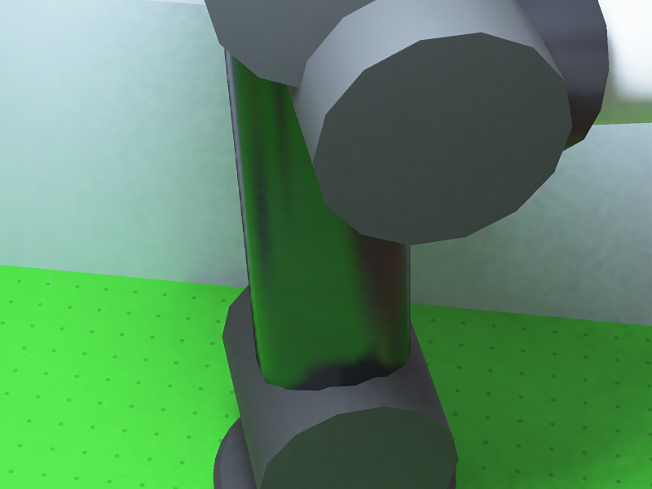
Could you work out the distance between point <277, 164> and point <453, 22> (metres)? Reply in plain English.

The straight-line distance between point <277, 164> and point <453, 22> is 0.124 meters.

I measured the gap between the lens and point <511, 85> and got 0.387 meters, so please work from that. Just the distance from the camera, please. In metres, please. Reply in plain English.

The range from the camera to point <511, 85> is 0.387 meters.

